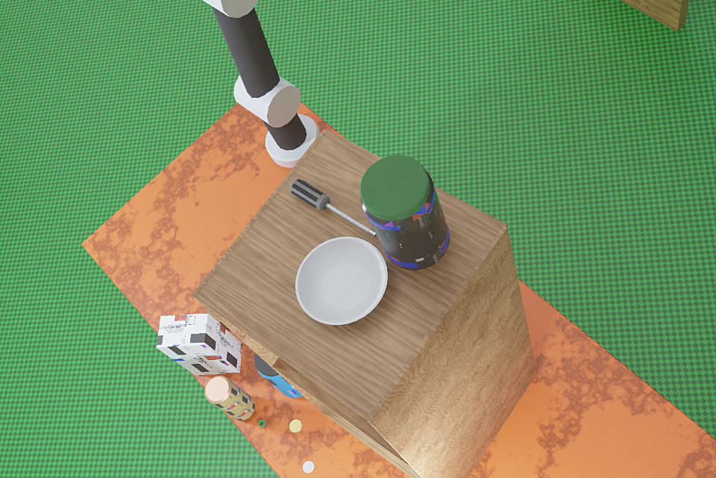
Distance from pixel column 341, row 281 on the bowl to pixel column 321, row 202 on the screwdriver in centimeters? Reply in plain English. Roughly 11 centimetres in a straight line.
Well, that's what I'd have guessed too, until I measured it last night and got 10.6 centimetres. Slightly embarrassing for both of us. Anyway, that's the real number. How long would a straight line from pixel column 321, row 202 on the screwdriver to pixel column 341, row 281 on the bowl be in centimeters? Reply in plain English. It comes to 10.6 centimetres.
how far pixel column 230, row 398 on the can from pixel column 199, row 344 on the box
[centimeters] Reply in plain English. Straight line: 11 centimetres.
